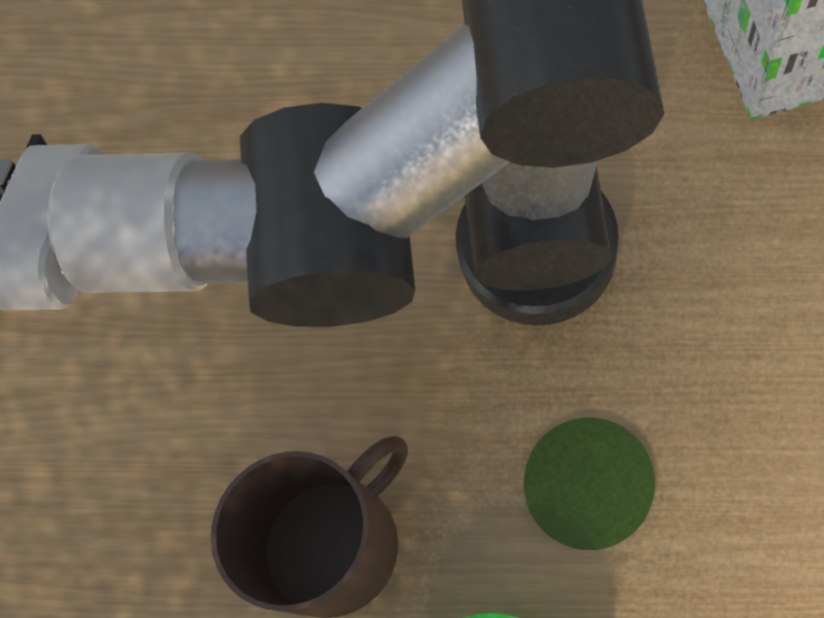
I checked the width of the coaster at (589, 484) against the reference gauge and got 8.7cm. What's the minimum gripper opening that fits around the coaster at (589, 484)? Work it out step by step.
True size ≈ 8.7 cm (given)
No estimate is needed, so the answer is 8.7 cm.
